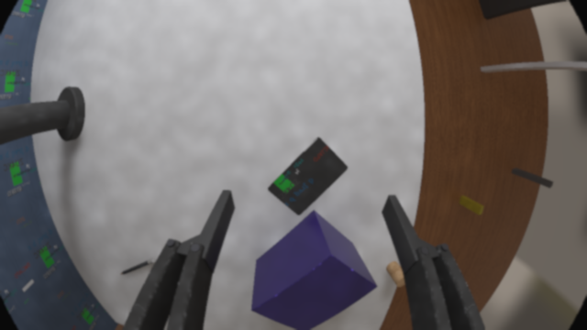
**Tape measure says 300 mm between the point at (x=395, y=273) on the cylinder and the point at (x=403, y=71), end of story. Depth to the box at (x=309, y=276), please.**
161 mm.

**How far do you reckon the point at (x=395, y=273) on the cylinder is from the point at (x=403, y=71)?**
300 mm.

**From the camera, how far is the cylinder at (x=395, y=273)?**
258 mm.

